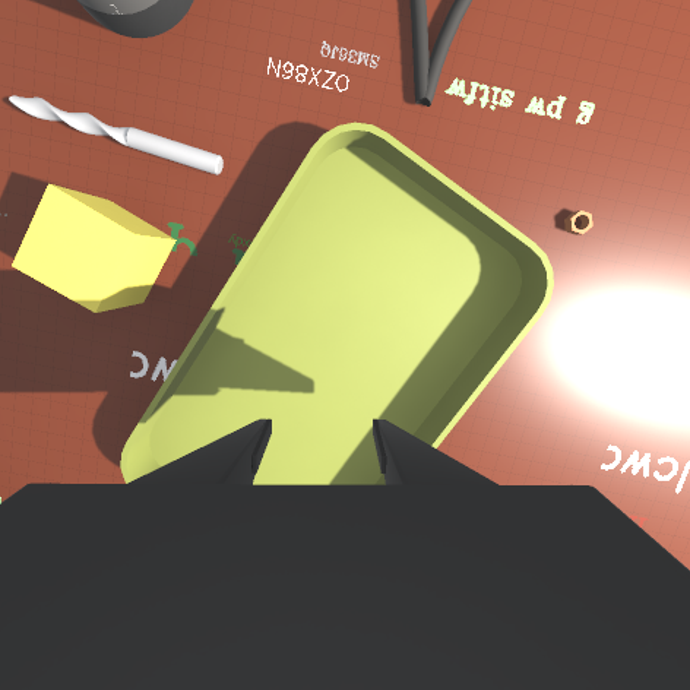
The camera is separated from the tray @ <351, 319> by 6.8 inches.
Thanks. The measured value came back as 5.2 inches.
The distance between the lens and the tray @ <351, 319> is 5.2 inches.
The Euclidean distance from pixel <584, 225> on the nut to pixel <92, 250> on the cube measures 6.5 inches.
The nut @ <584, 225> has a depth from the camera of 5 inches.
